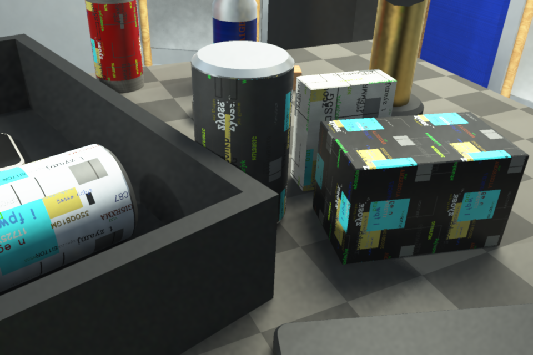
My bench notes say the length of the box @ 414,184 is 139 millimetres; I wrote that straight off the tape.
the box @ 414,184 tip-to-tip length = 139 millimetres
